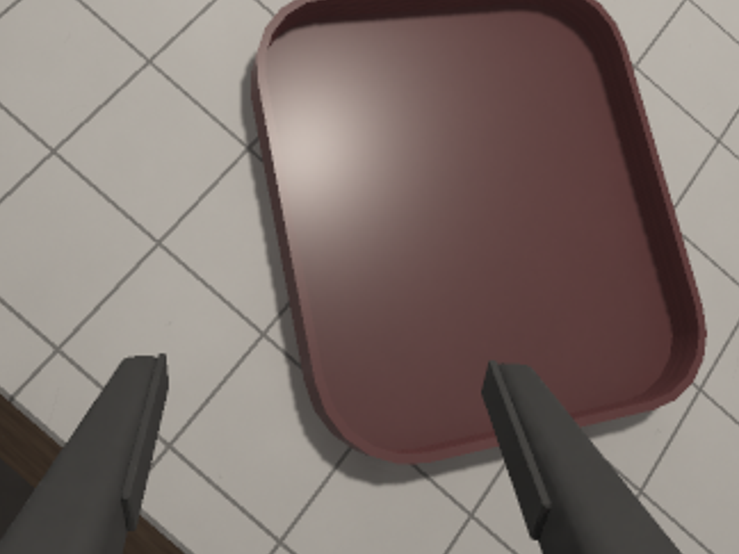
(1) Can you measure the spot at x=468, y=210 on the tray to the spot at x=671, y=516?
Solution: I'd say 0.133 meters.
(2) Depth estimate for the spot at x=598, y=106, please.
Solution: The depth is 0.274 meters.
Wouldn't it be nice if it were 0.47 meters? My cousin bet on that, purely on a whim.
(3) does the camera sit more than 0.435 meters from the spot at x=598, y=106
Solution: No.
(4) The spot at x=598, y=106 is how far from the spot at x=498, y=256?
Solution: approx 0.08 meters
